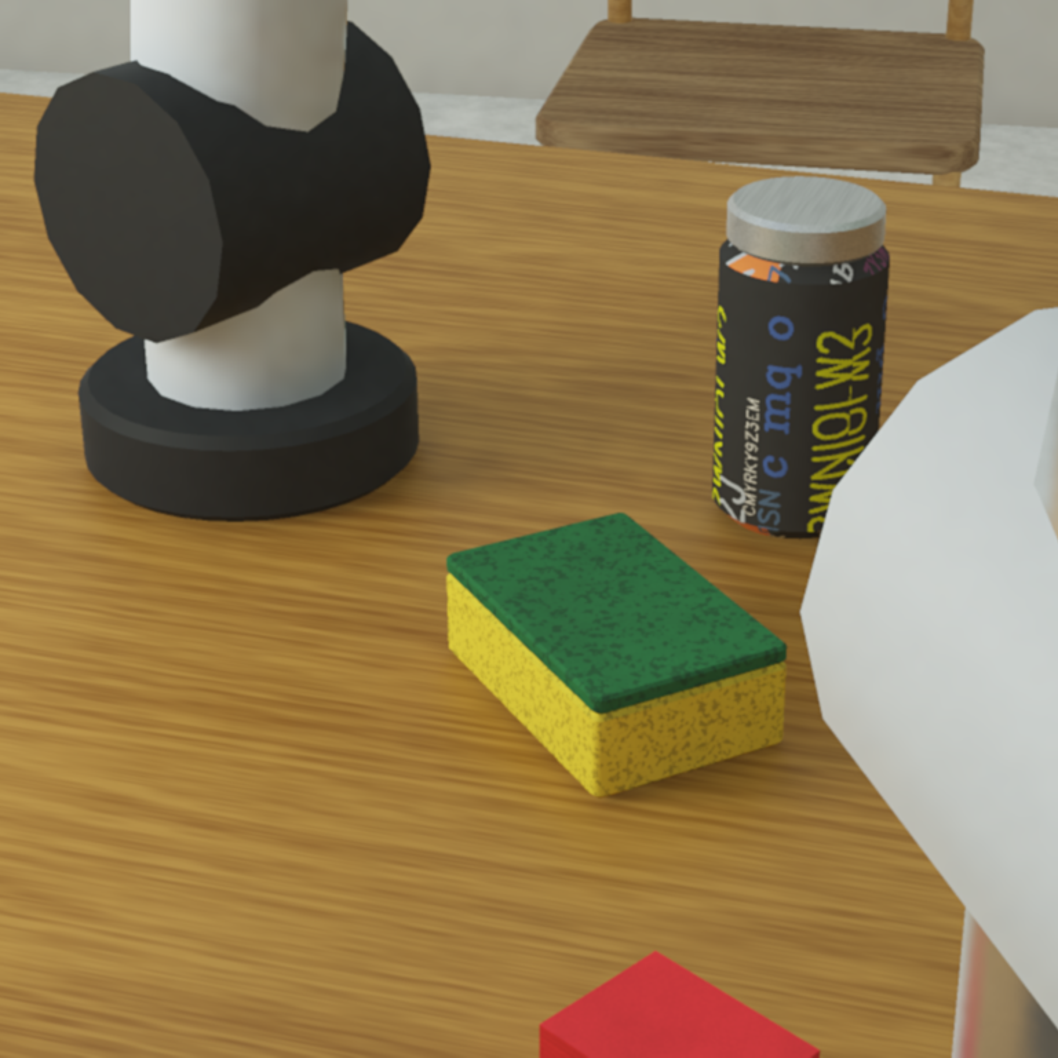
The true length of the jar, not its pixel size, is 0.131 m.
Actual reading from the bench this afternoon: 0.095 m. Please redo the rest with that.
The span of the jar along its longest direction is 0.095 m.
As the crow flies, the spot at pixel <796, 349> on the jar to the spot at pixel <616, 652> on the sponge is 0.115 m.
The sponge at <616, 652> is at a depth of 0.516 m.
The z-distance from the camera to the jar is 0.594 m.
